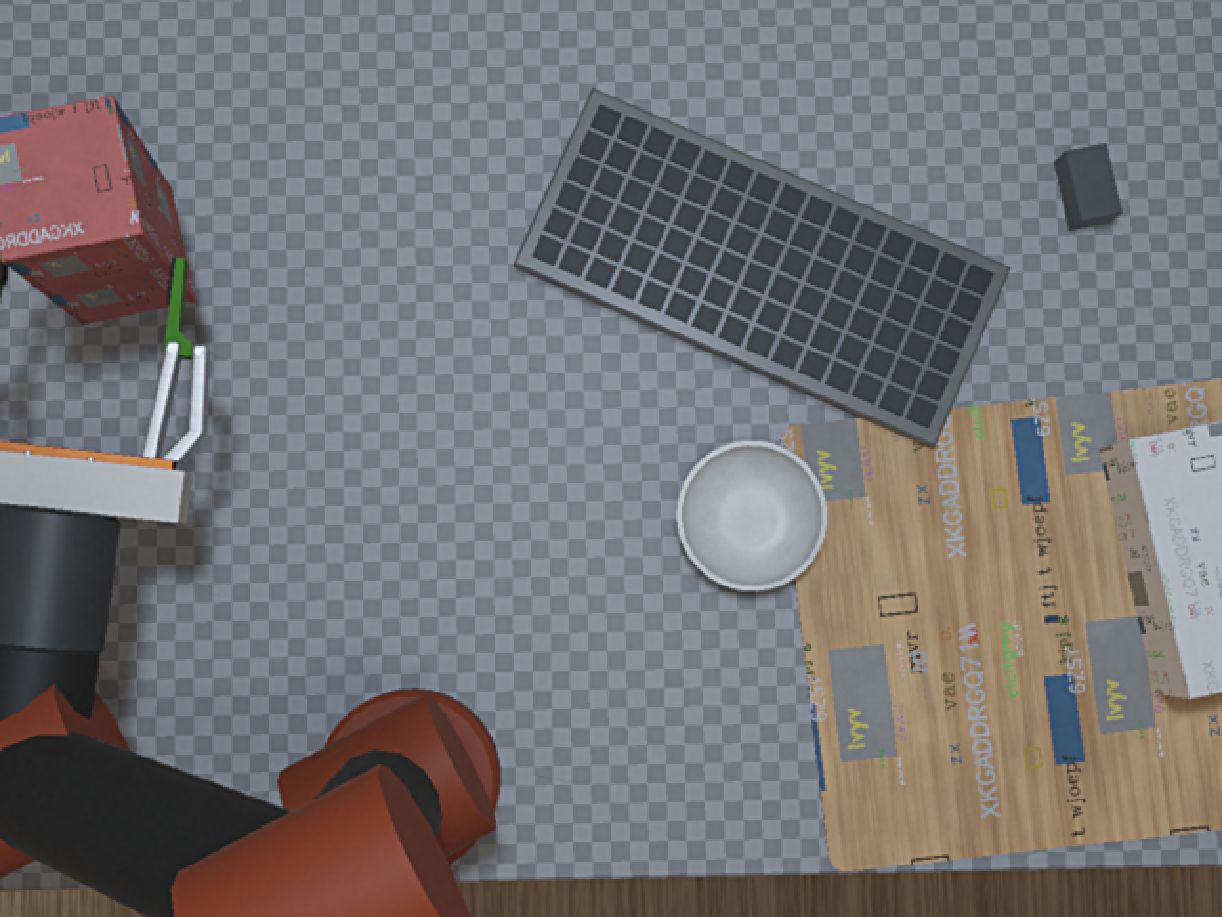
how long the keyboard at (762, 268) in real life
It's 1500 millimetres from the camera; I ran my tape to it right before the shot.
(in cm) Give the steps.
Distance from the camera = 150.0 cm (given)
Opposite edges: (552, 178), (973, 358)
Size in the image = √((973 − 552)² + (358 − 178)²) = 458 px
Focal length ≈ 1640 px
True size = distance from the camera × size in the image / focal length = 150.0 × 458 / 1640 = 41.9 cm
